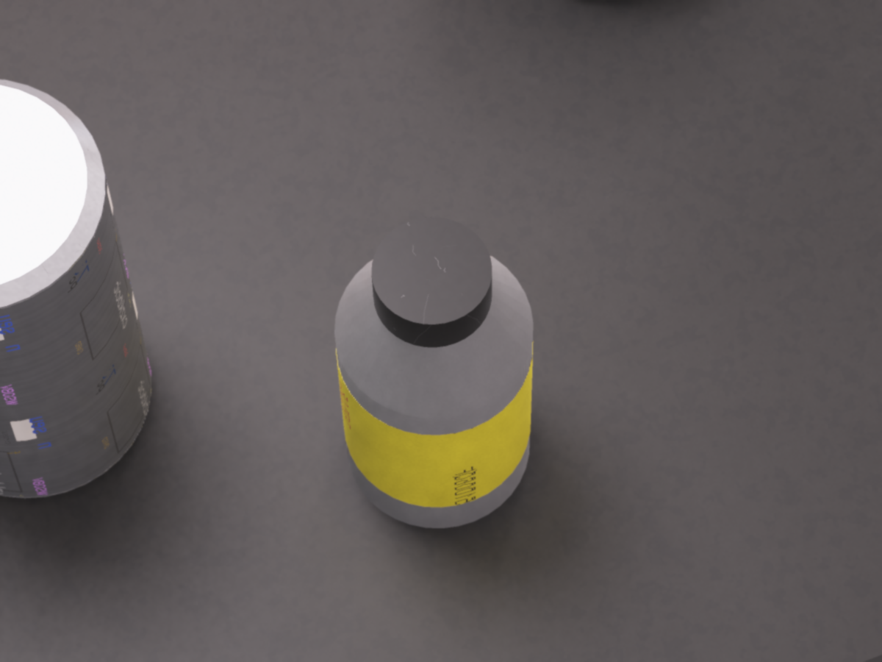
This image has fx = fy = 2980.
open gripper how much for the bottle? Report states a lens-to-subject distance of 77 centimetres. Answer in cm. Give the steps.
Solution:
Depth = 77.0 cm (given)
Opposite edges: (338, 370), (531, 374)
Span in the image = √((531 - 338)² + (374 - 370)²) = 193 px
Physical span = depth × span in the image / focal length = 77.0 × 193 / 2980 = 5.0 cm
